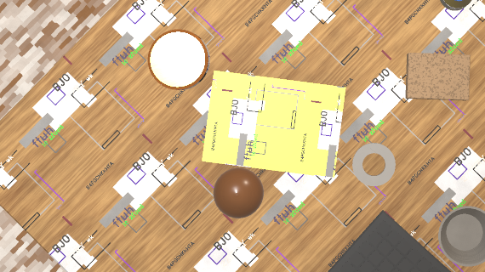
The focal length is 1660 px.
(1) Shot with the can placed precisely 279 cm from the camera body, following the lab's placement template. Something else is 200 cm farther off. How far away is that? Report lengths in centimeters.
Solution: 479
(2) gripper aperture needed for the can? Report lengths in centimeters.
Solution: 10
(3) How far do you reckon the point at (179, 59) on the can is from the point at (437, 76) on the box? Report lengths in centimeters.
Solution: 44
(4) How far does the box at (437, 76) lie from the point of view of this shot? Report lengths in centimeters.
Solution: 274
